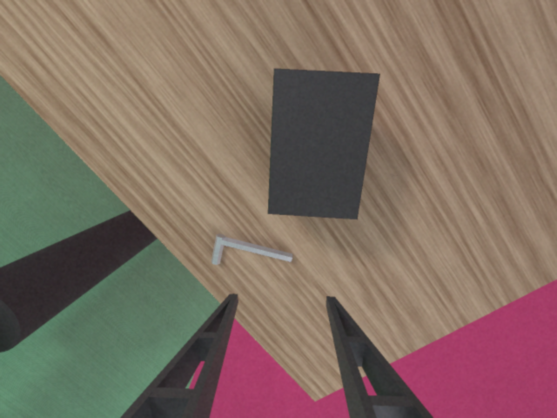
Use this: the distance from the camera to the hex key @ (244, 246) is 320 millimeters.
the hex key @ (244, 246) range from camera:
320 millimeters
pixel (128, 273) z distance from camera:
784 millimeters
